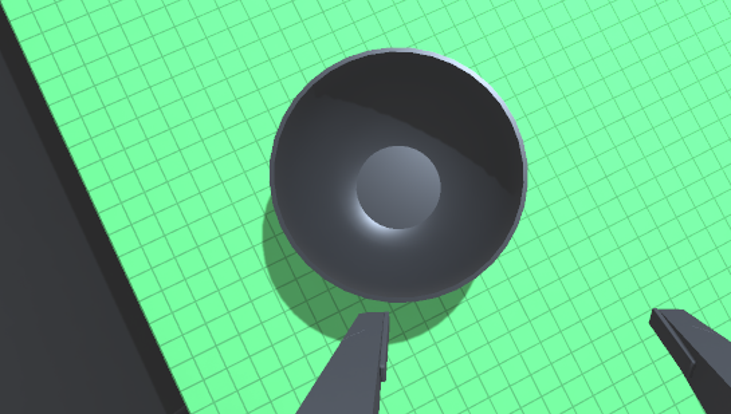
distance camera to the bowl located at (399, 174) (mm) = 356
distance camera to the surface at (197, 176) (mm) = 368
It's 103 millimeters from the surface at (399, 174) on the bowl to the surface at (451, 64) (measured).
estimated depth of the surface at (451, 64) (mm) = 325
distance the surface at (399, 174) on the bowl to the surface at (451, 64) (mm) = 103
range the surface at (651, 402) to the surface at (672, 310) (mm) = 319
